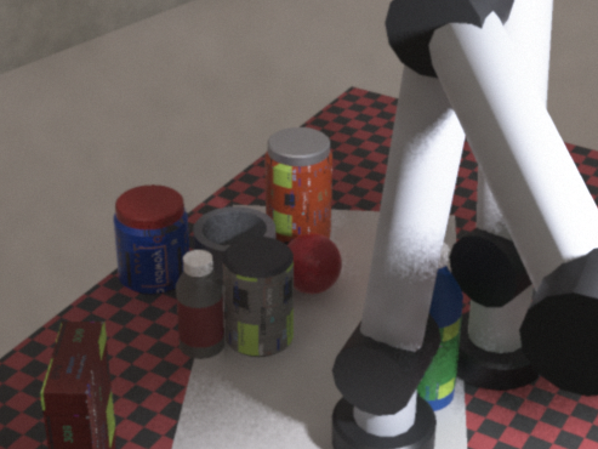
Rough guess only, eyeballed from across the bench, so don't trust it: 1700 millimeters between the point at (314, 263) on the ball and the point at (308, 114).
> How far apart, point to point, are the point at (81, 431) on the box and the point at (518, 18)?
It comes to 511 millimeters.
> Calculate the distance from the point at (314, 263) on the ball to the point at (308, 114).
roughly 2221 millimeters
